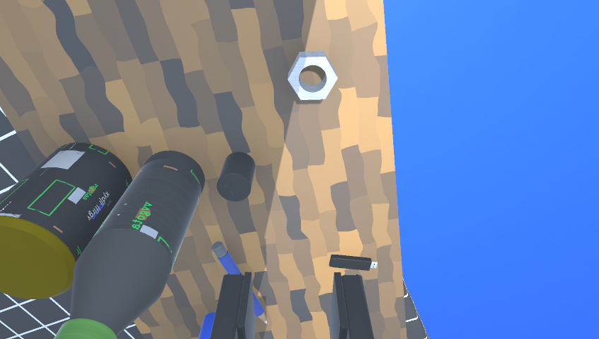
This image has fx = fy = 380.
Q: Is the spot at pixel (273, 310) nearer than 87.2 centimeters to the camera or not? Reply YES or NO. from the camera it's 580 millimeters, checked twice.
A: YES.
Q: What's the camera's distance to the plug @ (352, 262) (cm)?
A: 51.9 centimeters.
